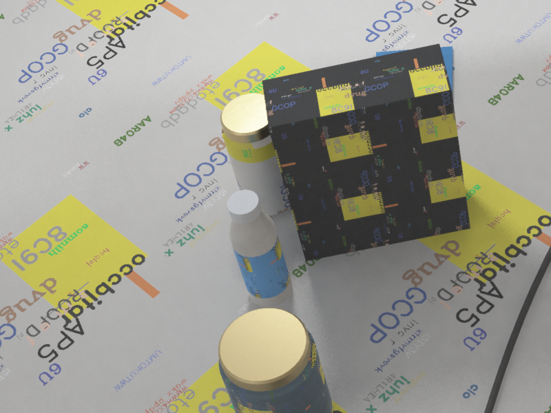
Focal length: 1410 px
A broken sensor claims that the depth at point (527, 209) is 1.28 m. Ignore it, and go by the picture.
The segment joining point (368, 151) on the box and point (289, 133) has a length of 0.08 m.
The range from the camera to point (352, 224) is 1.39 m.
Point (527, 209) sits 1.42 m from the camera.
